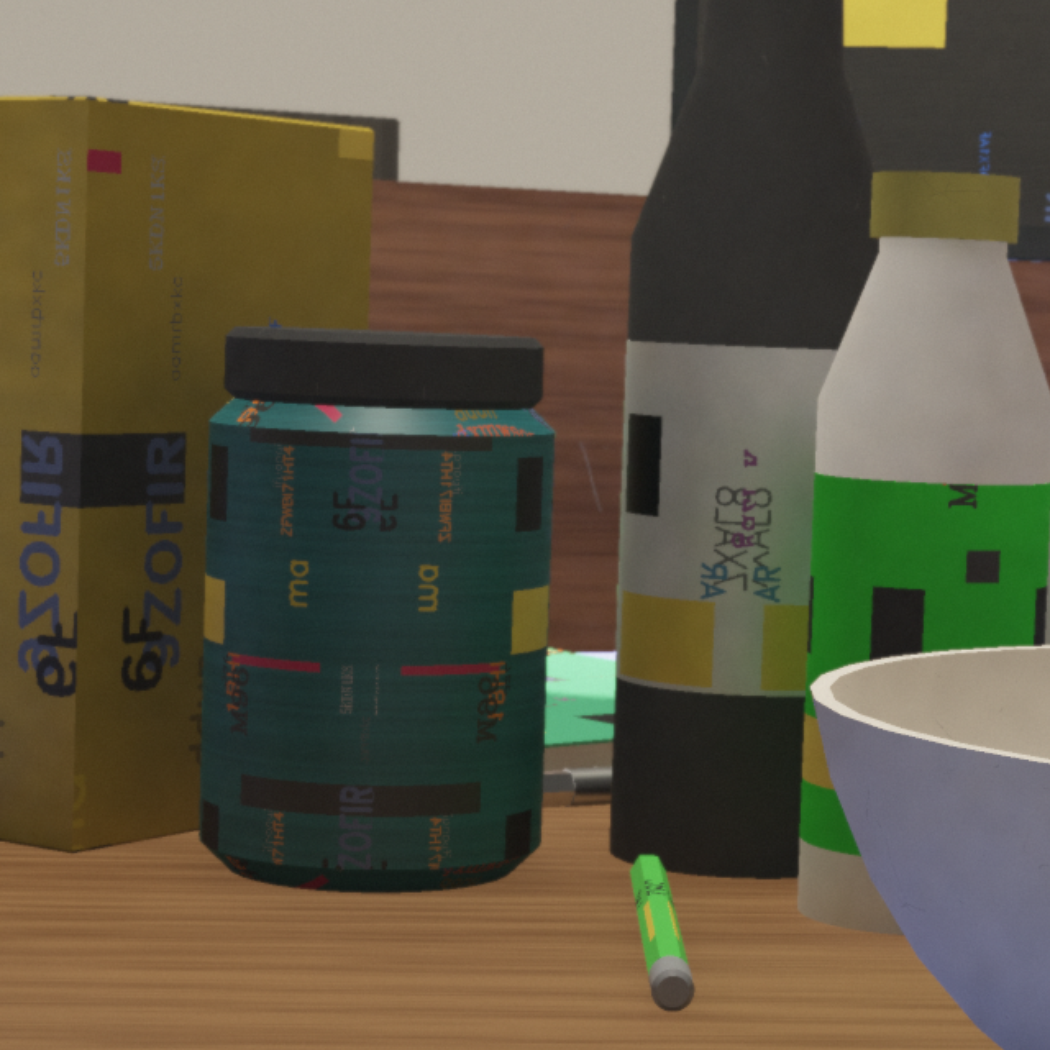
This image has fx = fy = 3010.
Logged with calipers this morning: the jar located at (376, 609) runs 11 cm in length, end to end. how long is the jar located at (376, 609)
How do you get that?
Physical span: about 11.0 cm (given)
Answer: 11.0 cm
